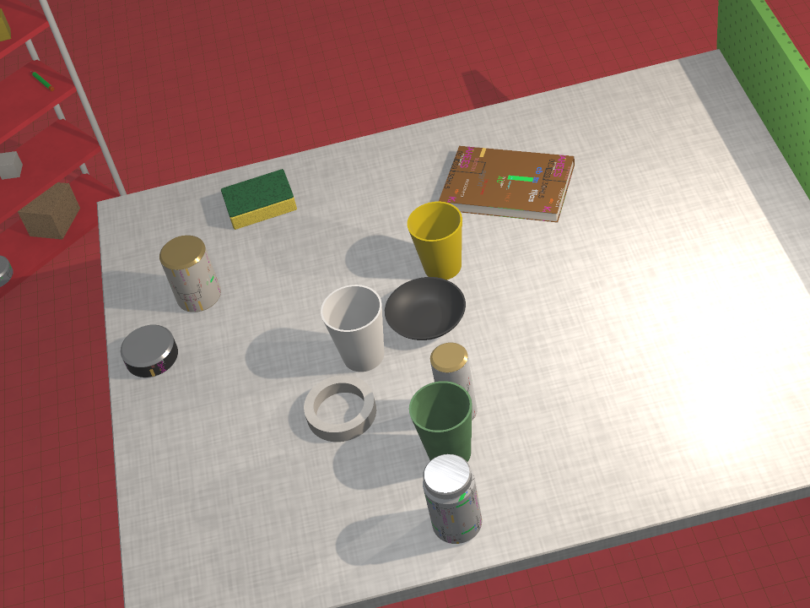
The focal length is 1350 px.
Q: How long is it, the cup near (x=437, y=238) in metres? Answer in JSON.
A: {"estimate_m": 0.12}
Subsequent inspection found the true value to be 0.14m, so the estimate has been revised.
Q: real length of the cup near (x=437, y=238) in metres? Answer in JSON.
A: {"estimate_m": 0.14}
